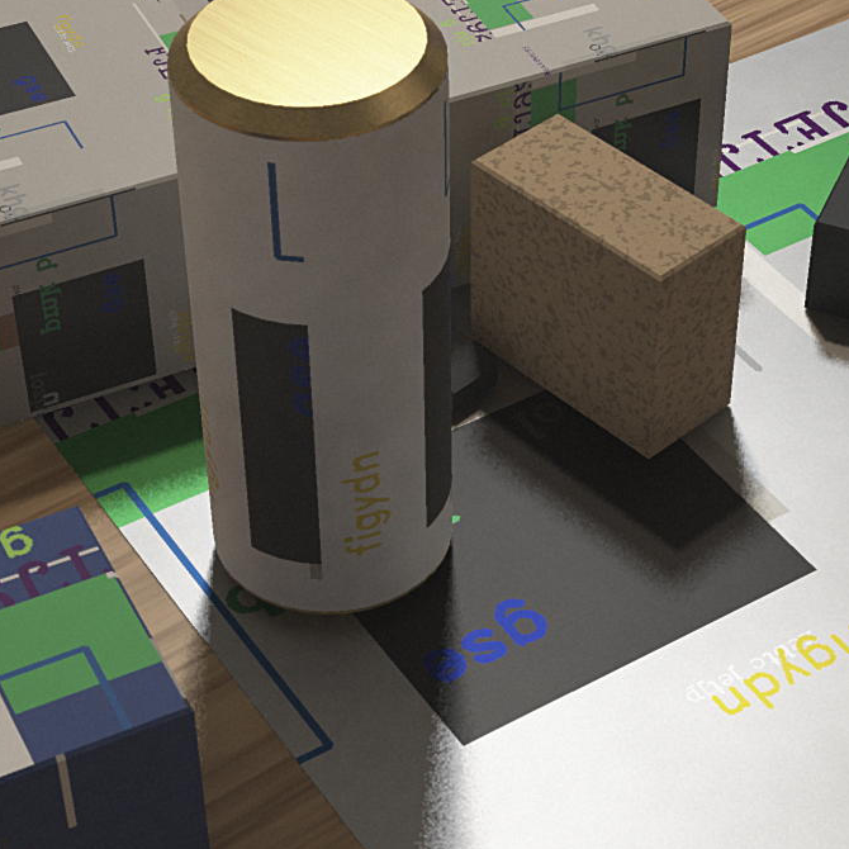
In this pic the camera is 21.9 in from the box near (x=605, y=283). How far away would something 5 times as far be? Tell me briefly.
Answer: That comes to 109.5 in.
